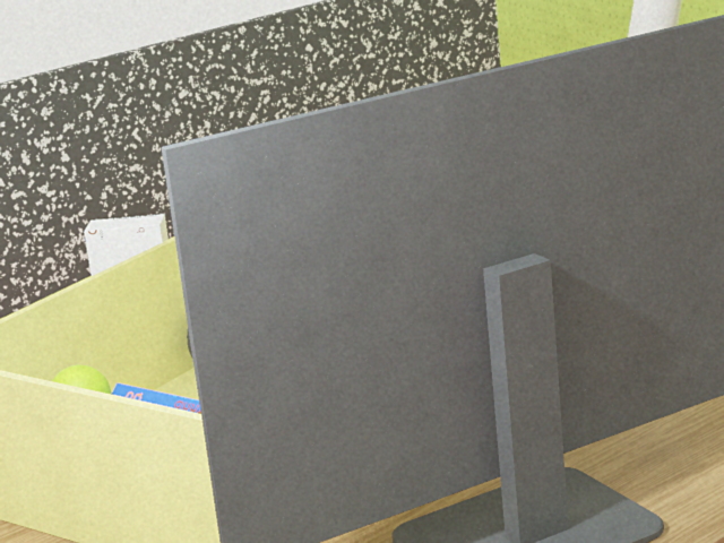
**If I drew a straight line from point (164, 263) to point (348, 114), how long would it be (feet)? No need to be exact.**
They're about 2 ft apart.

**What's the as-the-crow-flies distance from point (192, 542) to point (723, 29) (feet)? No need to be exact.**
Roughly 2 ft.

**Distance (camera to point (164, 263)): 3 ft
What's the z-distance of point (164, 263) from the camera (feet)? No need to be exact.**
3 ft, as you mentioned.

